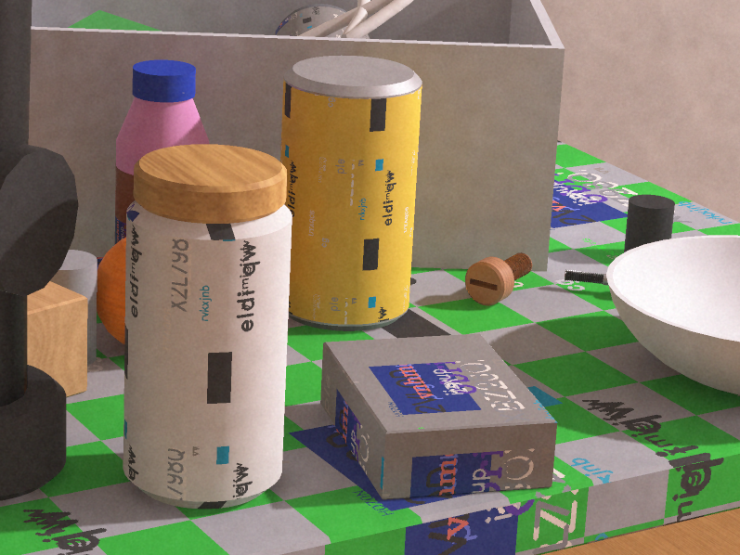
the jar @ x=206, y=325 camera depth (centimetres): 86.6
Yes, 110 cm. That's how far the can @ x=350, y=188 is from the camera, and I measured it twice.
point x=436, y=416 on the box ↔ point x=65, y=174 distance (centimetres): 18.6
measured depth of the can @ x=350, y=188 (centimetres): 110
